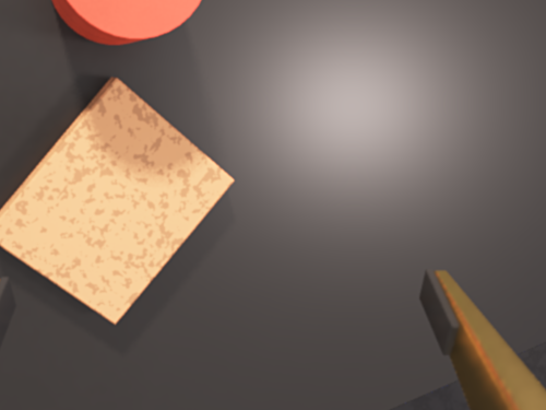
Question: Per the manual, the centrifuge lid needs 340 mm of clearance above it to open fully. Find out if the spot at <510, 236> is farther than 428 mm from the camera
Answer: Nope

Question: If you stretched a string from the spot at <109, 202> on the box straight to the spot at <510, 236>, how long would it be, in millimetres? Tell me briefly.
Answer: Around 239 mm, point to point.

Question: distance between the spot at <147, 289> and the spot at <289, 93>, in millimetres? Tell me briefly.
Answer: Roughly 119 mm in a straight line.

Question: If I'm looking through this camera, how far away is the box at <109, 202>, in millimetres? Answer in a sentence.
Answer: It's 260 mm away.

